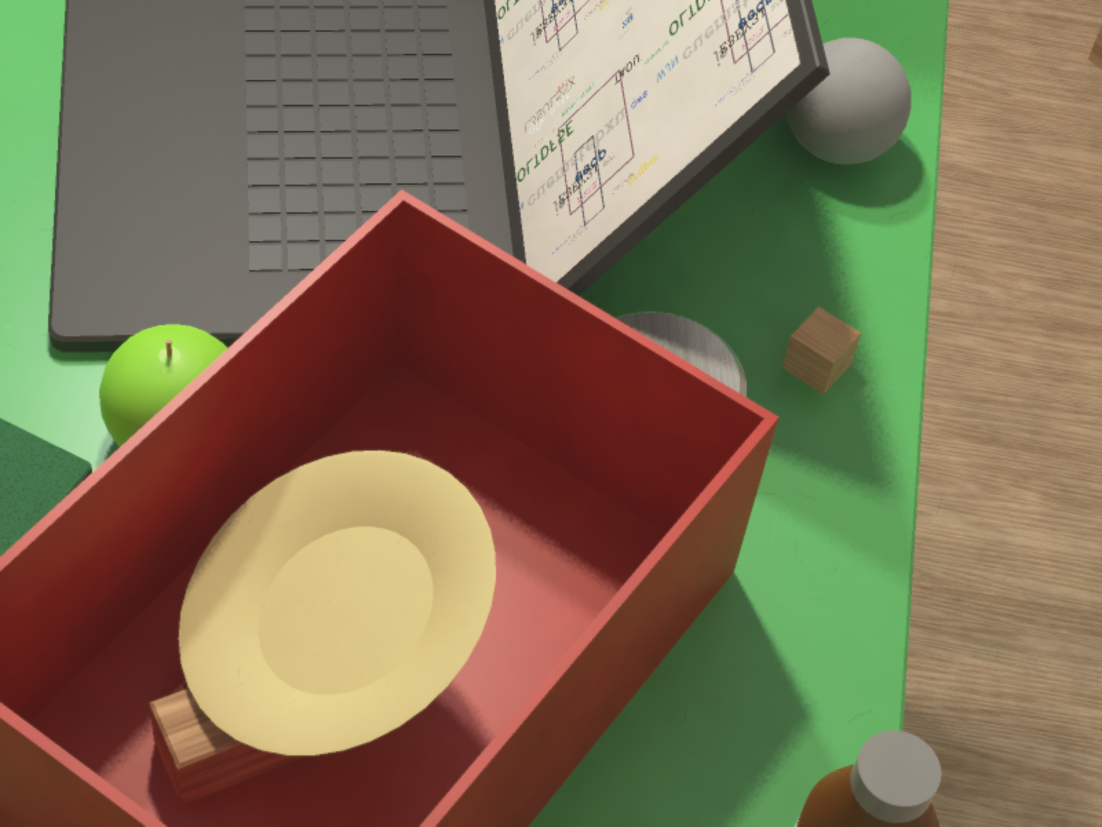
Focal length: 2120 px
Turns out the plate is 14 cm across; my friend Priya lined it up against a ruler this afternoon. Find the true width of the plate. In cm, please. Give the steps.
Real size = 14.0 cm (given)
Answer: 14.0 cm
